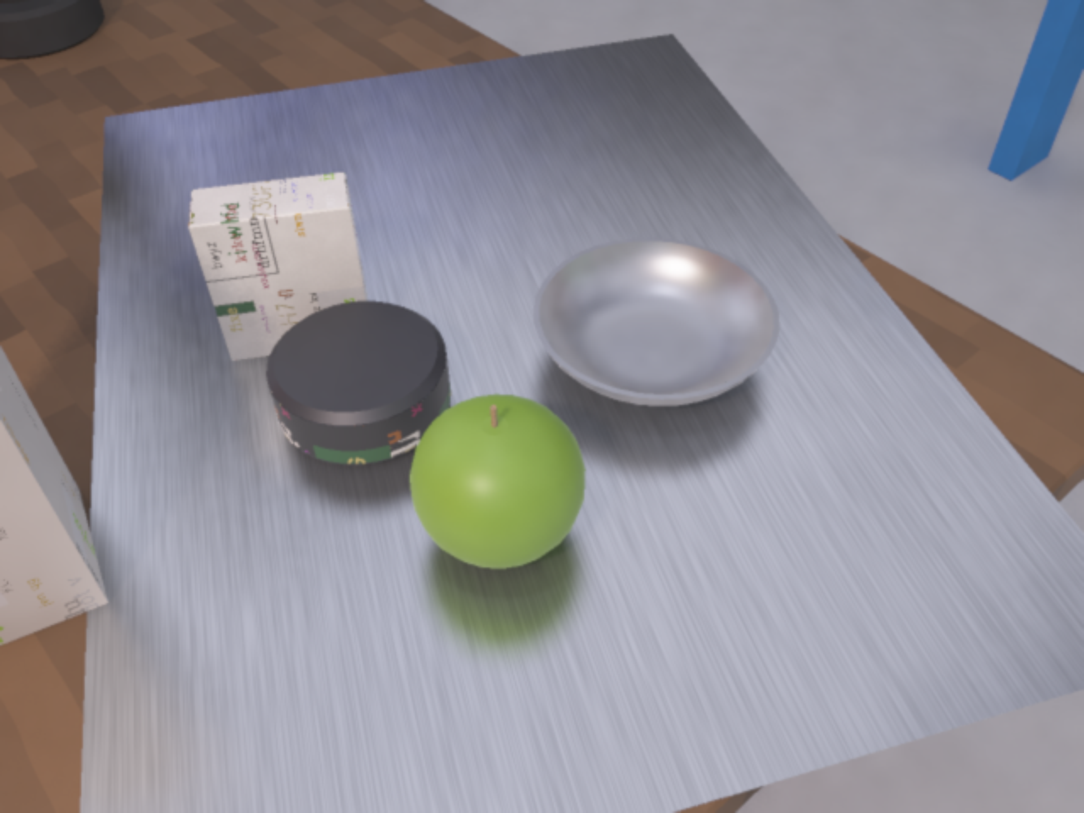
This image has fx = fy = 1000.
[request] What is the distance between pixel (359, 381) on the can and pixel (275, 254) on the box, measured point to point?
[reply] 7.8 centimeters
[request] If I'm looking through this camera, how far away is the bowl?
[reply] 53.1 centimeters
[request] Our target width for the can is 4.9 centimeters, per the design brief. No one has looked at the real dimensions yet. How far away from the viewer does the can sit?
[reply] 45.7 centimeters
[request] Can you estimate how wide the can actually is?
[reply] 8.3 centimeters
